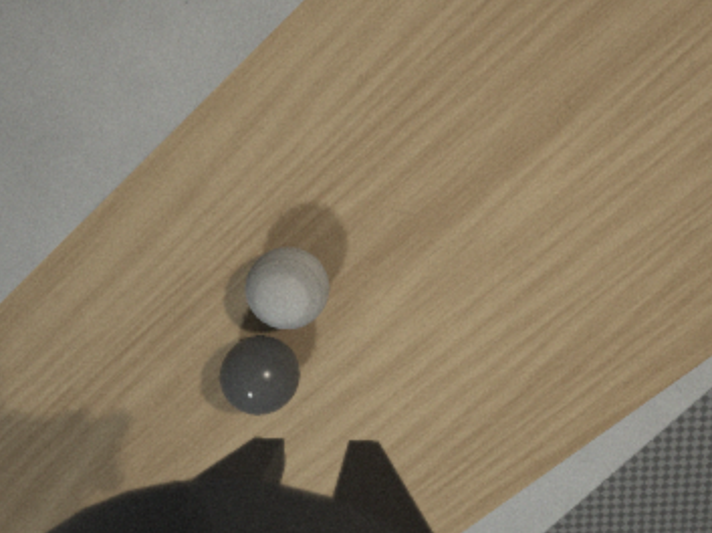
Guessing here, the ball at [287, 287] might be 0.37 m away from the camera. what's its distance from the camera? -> About 0.304 m.
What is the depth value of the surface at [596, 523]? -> Approximately 1.292 m.
